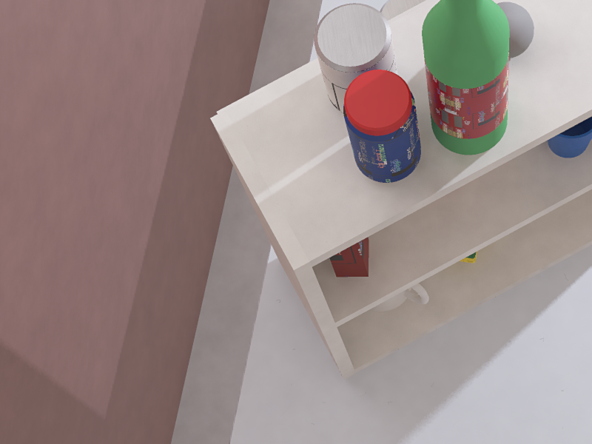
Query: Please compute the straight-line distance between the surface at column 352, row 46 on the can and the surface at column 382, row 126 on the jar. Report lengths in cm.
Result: 9.8 centimeters
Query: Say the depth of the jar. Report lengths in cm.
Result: 118.5 centimeters
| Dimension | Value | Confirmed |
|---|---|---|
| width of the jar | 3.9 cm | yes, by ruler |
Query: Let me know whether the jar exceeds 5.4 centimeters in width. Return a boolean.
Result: false
